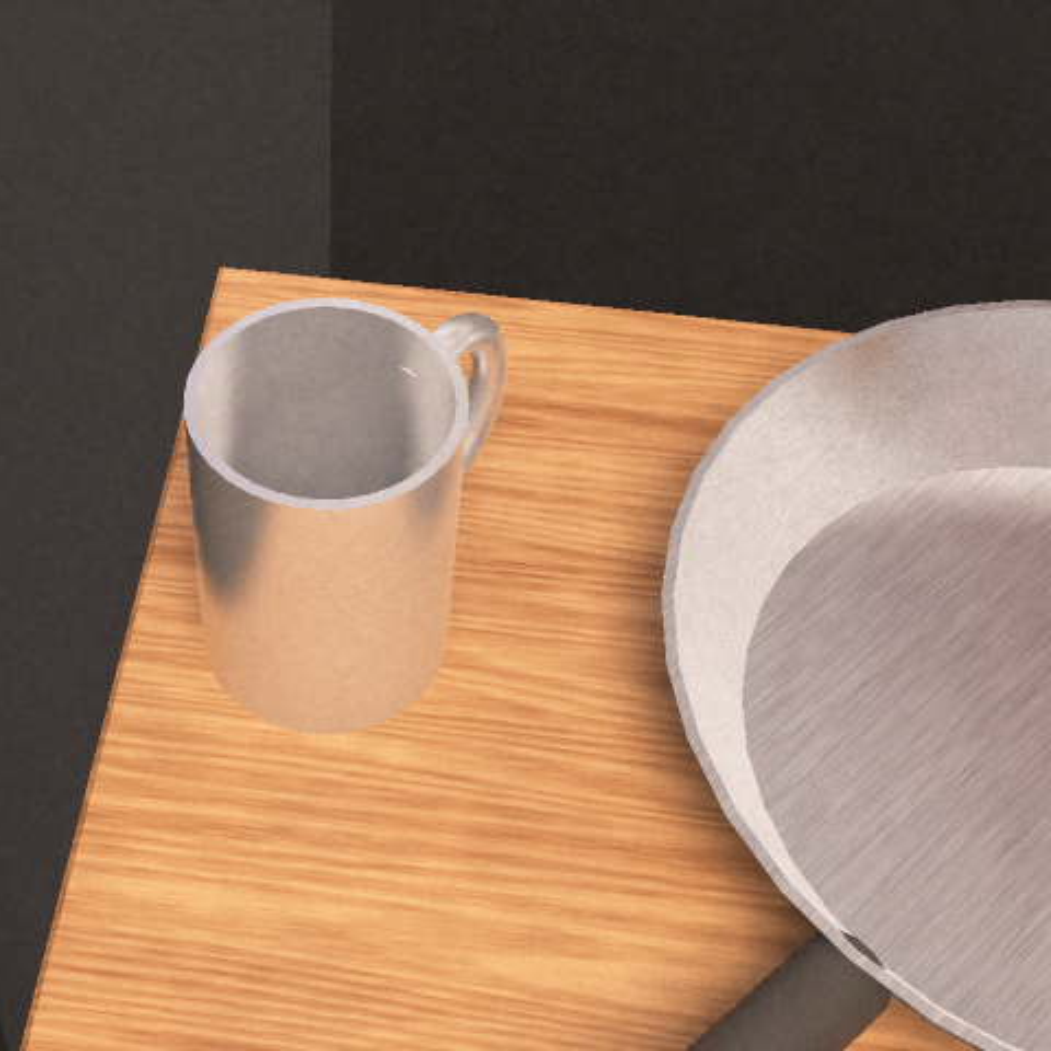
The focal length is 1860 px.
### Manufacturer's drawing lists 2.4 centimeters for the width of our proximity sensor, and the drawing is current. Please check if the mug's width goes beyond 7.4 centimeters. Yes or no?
no

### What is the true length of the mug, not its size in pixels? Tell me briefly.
Probably 11.3 centimeters.

